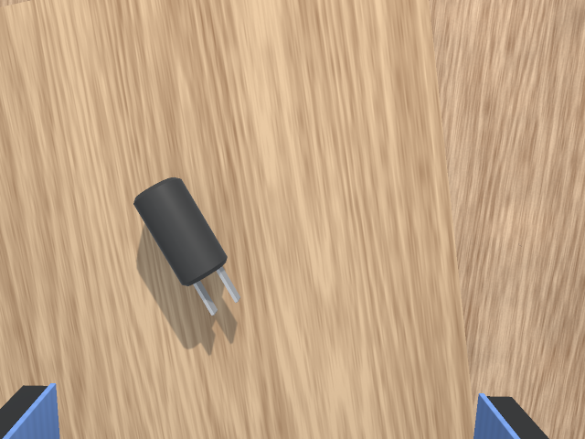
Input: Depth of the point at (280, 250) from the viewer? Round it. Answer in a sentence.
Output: The point at (280, 250) sits 22 cm from the camera.
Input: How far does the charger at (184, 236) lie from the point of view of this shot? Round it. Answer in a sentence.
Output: The distance between the lens and the charger at (184, 236) is 20 cm.
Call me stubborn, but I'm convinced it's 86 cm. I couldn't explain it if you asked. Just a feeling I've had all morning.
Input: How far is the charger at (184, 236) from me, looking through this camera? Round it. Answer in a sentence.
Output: The range from the camera to the charger at (184, 236) is 20 cm.
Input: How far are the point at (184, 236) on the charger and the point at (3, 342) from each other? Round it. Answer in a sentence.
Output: From the point at (184, 236) on the charger to the point at (3, 342) it is 13 cm.
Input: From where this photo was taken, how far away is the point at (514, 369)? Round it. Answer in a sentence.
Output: The range from the camera to the point at (514, 369) is 22 cm.
